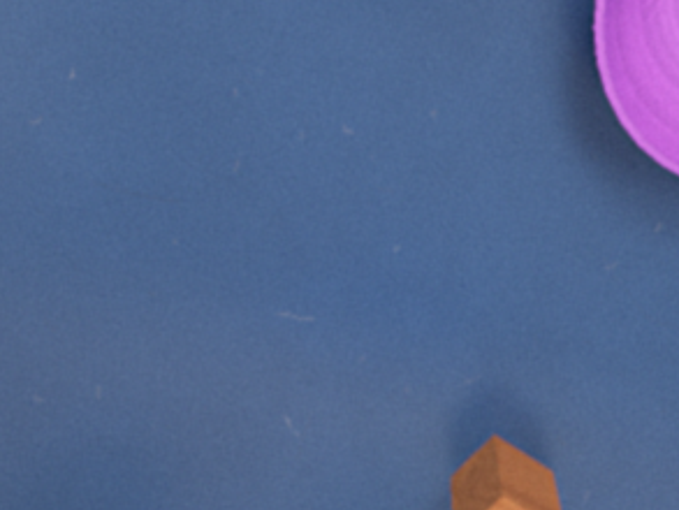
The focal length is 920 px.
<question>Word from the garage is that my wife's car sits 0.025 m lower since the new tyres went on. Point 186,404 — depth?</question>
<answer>About 0.482 m</answer>
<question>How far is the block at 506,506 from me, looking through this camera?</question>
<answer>About 0.435 m</answer>
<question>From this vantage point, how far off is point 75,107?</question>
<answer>About 0.413 m</answer>
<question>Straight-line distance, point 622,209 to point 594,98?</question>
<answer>About 0.055 m</answer>
